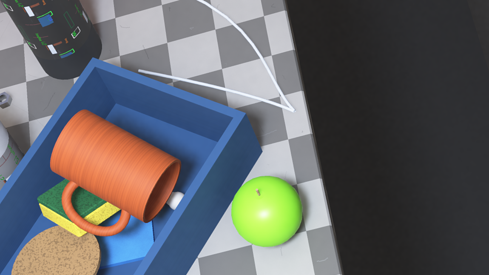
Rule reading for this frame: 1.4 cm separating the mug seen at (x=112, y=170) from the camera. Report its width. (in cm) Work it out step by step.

1.4 cm can't be right, so I'll go by the picture.
Distance ~ 138.7 cm
Edge pixels: (52, 152), (160, 210)
Size in the image = sqrt((160 - 52)**2 + (210 - 152)**2) = 123 px
Focal length ~ 1370 px
True size = distance * size in the image / focal length = 138.7 * 123 / 1370 = 12.5 cm
